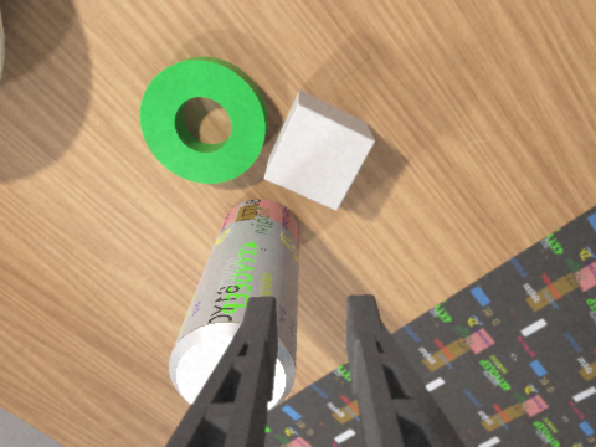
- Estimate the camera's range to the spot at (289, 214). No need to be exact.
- 29 centimetres
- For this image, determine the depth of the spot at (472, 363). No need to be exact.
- 123 centimetres
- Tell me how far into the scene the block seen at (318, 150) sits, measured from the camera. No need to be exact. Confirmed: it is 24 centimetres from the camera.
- 24 centimetres
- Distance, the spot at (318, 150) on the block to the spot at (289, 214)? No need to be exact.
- 7 centimetres
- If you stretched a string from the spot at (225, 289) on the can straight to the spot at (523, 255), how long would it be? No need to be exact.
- 108 centimetres
